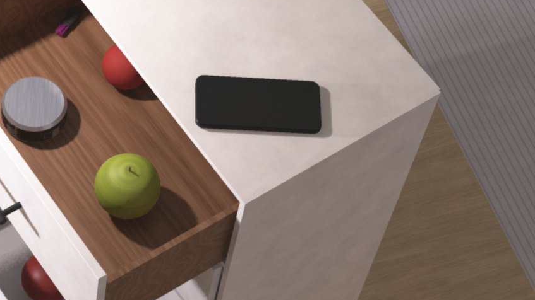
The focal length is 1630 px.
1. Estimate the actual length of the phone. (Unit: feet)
0.5 ft.
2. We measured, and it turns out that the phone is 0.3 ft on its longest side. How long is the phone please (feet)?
0.3 ft.
